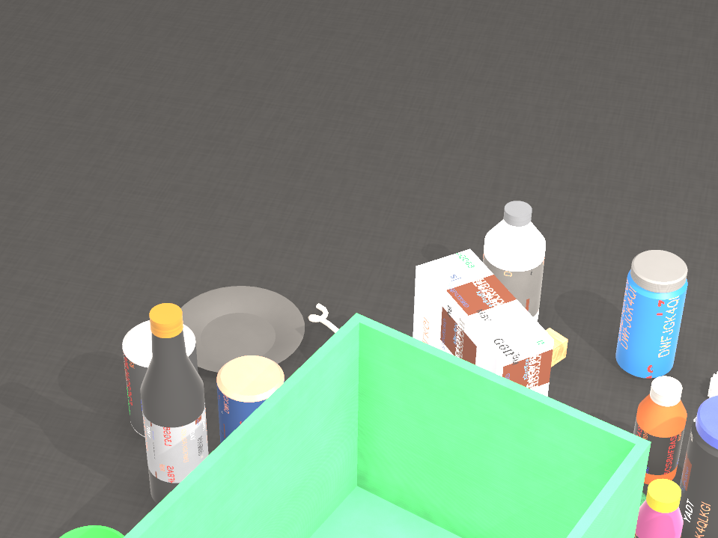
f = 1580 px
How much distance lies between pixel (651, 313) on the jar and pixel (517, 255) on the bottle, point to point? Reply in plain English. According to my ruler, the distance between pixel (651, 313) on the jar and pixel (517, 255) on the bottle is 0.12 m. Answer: A straight line from pixel (651, 313) on the jar to pixel (517, 255) on the bottle would be 0.12 m long.
